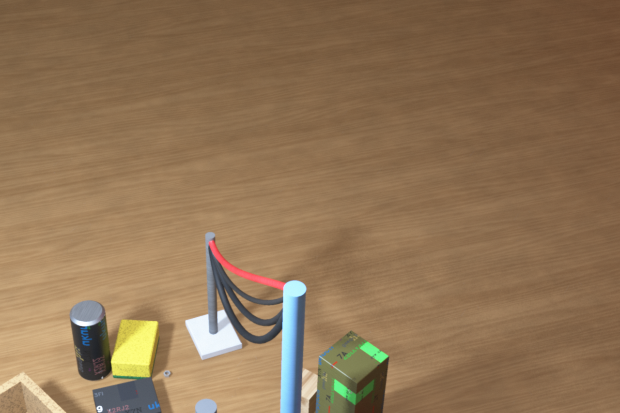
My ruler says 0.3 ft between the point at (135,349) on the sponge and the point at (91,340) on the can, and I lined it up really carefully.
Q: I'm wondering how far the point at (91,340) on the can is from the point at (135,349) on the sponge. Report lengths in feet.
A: 0.3 ft
